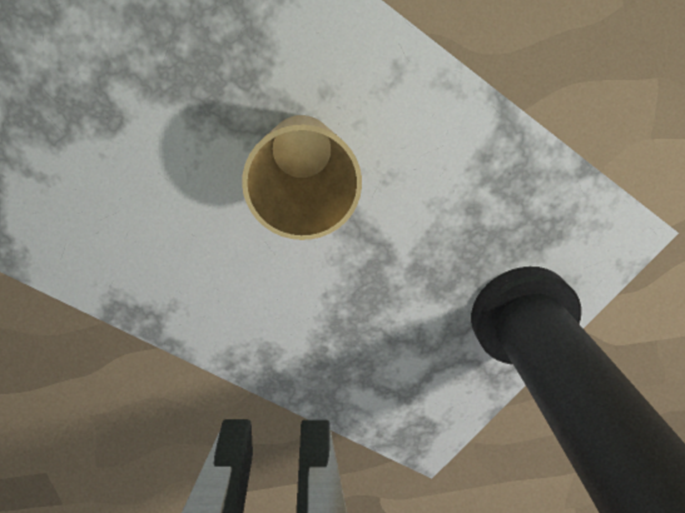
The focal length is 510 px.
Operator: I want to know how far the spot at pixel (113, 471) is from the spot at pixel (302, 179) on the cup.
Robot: about 0.355m
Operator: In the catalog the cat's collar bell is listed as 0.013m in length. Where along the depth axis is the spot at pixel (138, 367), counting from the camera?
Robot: about 0.452m
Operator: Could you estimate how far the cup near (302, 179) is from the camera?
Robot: about 0.382m
